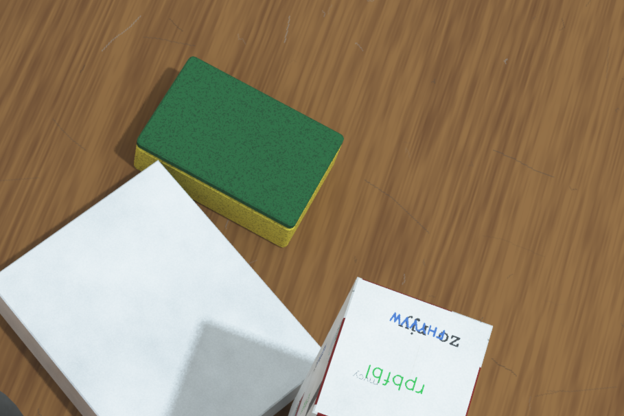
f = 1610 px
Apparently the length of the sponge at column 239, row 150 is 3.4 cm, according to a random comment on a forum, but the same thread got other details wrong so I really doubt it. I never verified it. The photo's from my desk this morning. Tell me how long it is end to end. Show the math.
Depth ≈ 92.1 cm
Edges: (157, 107), (316, 193)
Span in pixels = √((316 − 157)² + (193 − 107)²) = 181 px
True span = depth × span in pixels / focal length = 92.1 × 181 / 1610 = 10.4 cm
